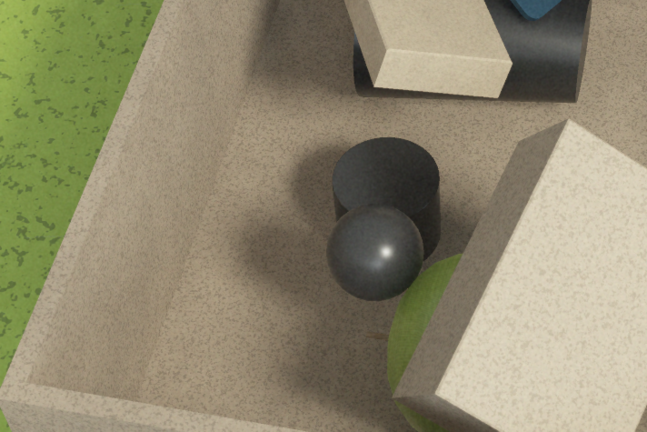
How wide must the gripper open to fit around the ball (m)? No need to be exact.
0.04 metres.
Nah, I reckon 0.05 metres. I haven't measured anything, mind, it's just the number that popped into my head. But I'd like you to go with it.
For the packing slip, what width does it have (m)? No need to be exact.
0.04 metres.
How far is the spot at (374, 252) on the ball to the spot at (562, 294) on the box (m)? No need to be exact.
0.09 metres.
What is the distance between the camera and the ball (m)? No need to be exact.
0.62 metres.
